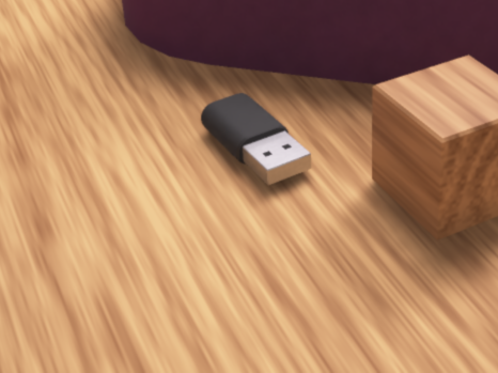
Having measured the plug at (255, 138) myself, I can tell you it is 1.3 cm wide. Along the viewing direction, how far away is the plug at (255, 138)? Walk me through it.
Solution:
True size = 1.3 cm (given)
Edges: (236, 158), (275, 120)
Size in the image = sqrt((275 - 236)^2 + (158 - 120)^2) = 54 px
Focal length ≈ 1010 px
Distance from the camera = focal length * true size / size in the image = 1010 * 1.3 / 54 = 24.3 cm
